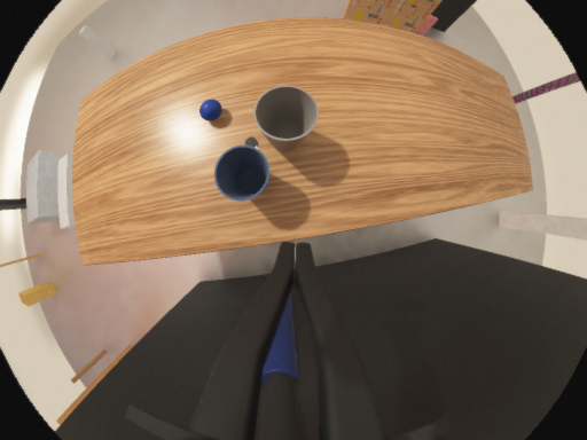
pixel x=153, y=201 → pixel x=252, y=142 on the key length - 9 in.
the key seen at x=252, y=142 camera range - 13 in.
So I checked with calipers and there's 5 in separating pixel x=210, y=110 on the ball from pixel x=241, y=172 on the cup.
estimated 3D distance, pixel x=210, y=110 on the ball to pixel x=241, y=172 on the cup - 5 in.
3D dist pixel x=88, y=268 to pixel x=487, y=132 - 106 in.
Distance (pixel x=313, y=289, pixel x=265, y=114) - 11 in.
